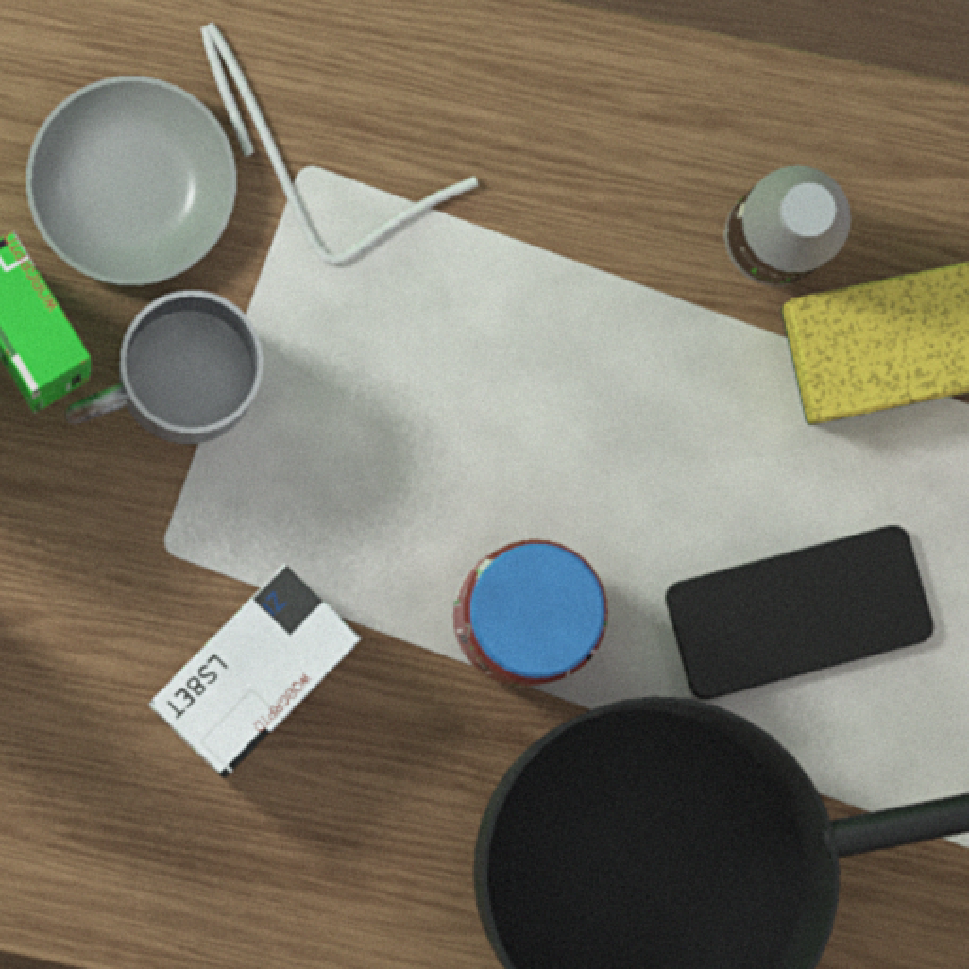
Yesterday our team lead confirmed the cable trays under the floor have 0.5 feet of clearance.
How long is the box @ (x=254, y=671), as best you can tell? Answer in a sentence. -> The longest visible dimension of the box @ (x=254, y=671) is 0.4 feet.
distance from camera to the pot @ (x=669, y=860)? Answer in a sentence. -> The depth of the pot @ (x=669, y=860) is 11.1 feet.
